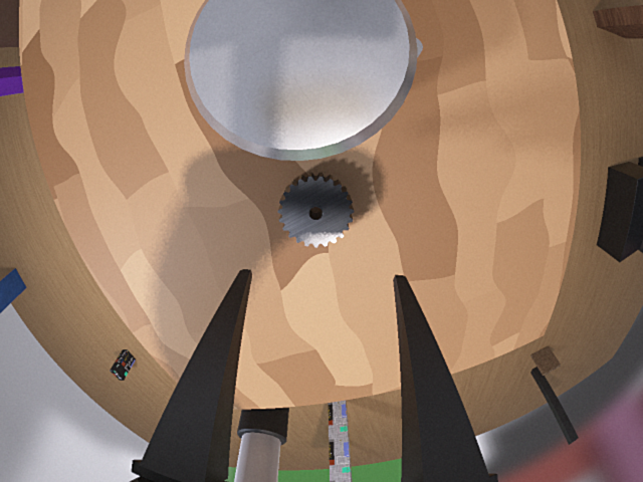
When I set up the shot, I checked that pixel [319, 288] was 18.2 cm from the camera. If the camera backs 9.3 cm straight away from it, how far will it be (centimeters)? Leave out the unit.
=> 27.5
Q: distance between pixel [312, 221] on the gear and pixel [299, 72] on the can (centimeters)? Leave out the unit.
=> 10
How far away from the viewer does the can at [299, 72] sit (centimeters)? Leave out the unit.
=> 5
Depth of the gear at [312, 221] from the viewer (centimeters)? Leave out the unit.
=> 14.7
